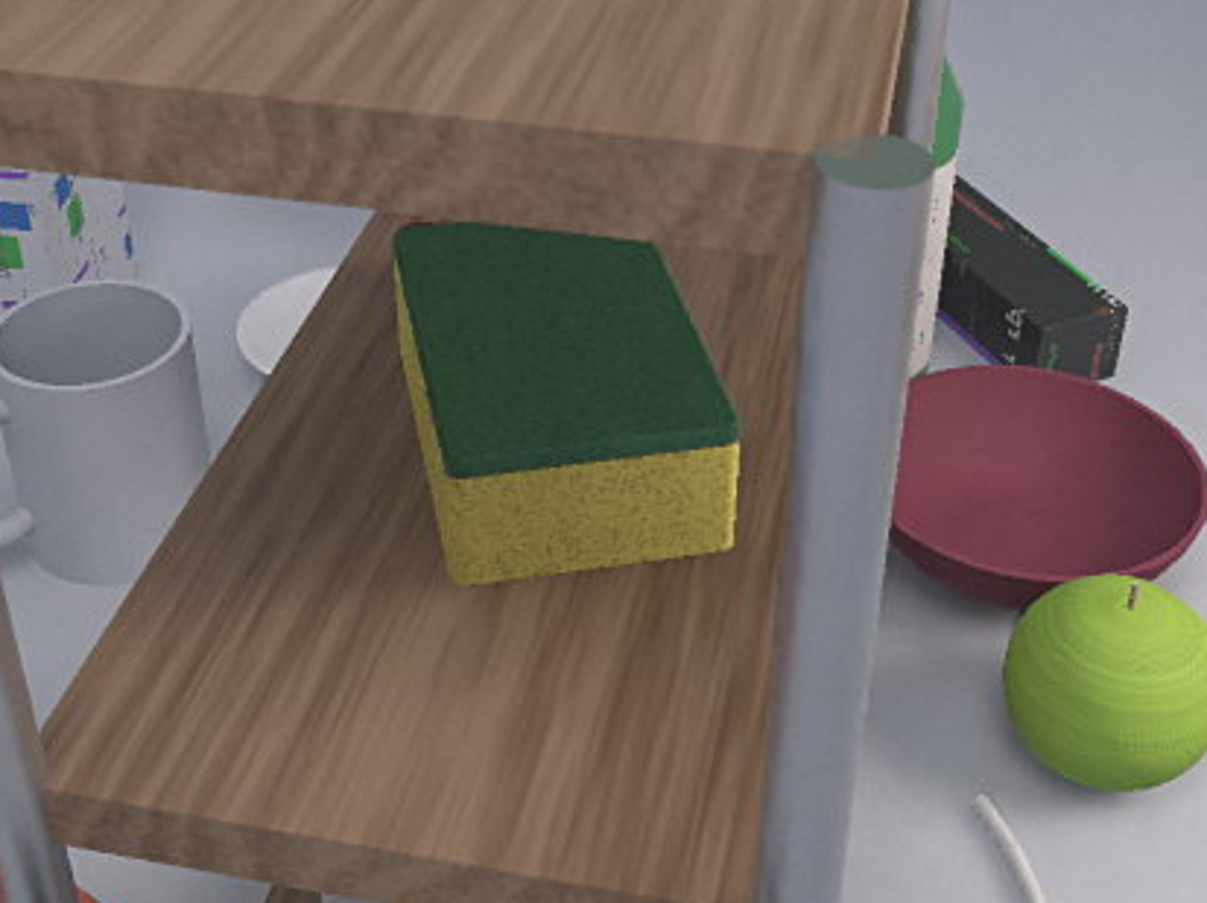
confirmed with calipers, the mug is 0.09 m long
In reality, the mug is 0.06 m wide.
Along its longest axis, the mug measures 0.09 m.
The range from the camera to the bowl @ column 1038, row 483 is 0.56 m.
